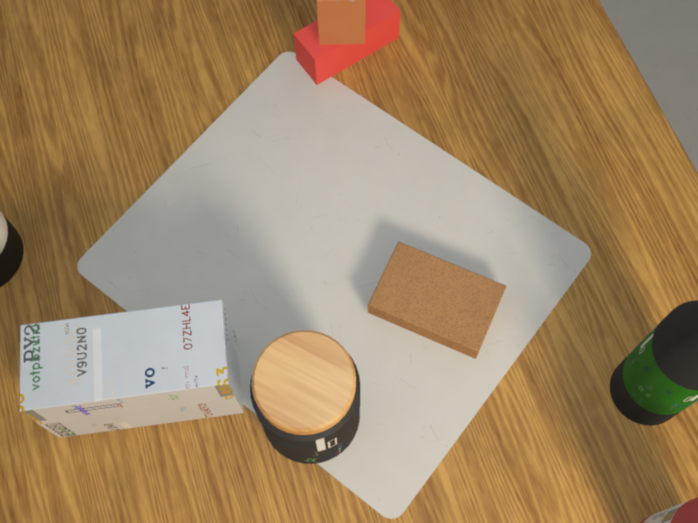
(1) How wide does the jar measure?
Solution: about 3.1 inches
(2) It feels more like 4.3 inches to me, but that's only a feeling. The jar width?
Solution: about 3.1 inches
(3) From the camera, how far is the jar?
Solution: about 24.4 inches
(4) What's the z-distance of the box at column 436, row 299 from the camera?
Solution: about 29.4 inches
